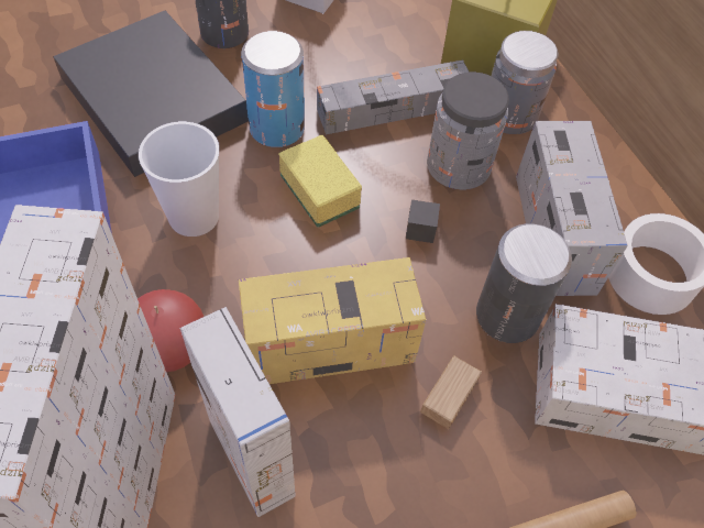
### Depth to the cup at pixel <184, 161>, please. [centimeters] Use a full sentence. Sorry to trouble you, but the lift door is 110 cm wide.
The distance from the camera to the cup at pixel <184, 161> is 80 cm.

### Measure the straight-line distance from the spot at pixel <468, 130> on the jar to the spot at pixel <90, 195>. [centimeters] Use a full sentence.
Going straight from the spot at pixel <468, 130> on the jar to the spot at pixel <90, 195> covers 41.8 cm.

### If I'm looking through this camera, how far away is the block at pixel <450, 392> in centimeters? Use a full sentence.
Measured from the camera, the block at pixel <450, 392> is 71 cm away.

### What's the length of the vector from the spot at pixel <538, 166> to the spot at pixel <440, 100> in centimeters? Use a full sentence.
Measured point to point, the spot at pixel <538, 166> and the spot at pixel <440, 100> are 12.5 cm apart.

